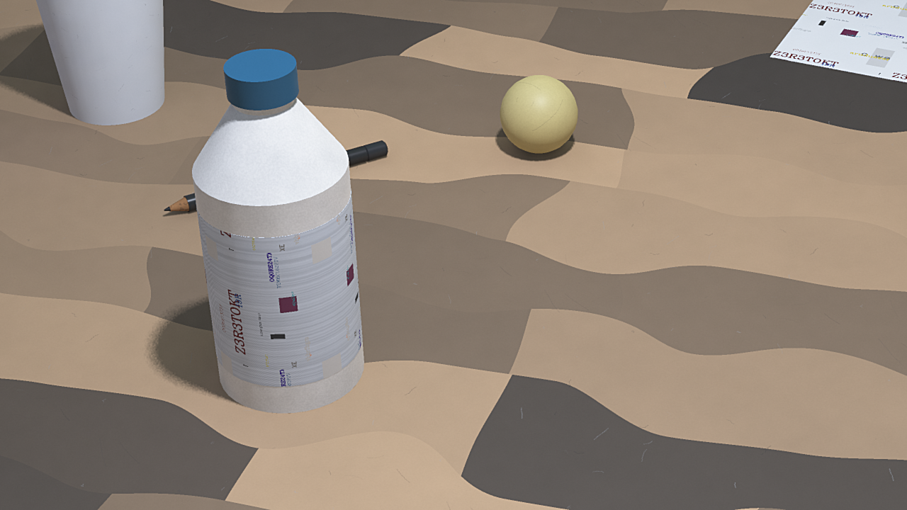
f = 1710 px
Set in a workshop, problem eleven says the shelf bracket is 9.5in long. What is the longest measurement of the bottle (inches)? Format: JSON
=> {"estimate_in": 6.4}
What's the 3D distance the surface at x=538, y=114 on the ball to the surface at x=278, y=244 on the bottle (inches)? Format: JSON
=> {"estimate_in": 9.8}
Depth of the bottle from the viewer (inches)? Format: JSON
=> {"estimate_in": 28.1}
